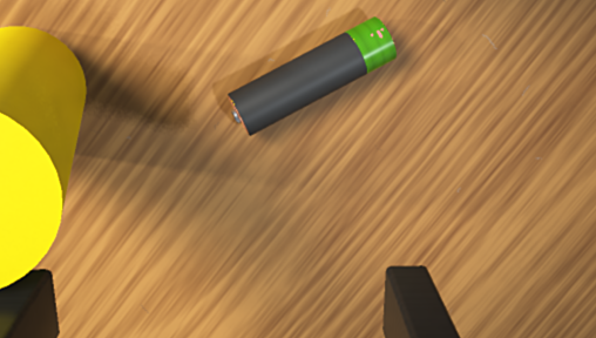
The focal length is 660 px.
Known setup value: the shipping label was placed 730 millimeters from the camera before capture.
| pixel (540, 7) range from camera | 215 millimeters. |
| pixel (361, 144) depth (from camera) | 216 millimeters. |
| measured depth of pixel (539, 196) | 240 millimeters. |
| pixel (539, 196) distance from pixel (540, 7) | 68 millimeters. |
